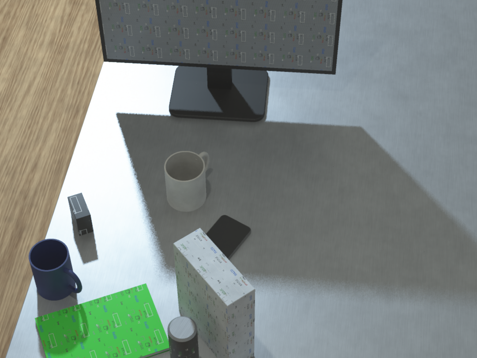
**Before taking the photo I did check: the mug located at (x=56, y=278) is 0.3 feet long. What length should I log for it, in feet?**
0.3 feet.

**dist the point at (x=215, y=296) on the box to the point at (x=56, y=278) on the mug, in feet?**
0.9 feet.

